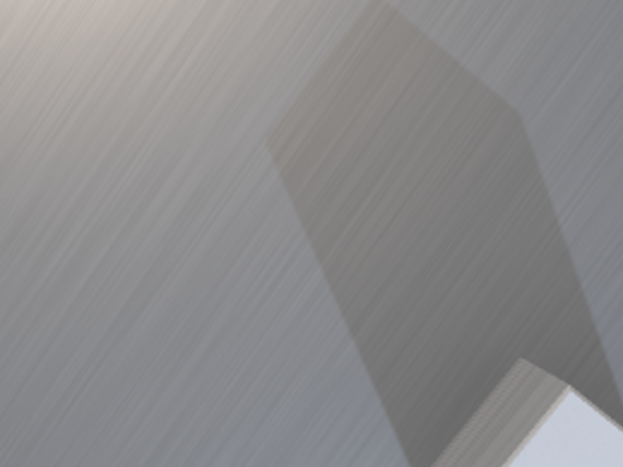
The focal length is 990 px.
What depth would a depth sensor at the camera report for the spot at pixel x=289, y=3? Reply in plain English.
Roughly 19.6 cm.
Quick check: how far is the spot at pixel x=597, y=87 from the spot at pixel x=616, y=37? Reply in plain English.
It's about 1 cm.
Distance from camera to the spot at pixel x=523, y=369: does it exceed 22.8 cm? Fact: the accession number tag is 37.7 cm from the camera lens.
No.
